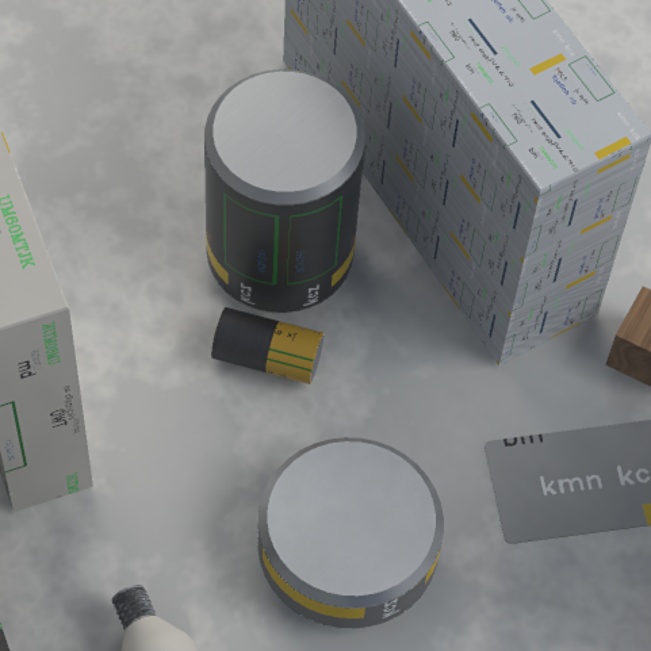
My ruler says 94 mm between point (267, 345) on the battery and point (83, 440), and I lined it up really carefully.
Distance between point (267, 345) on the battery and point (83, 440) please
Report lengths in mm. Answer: 94 mm.
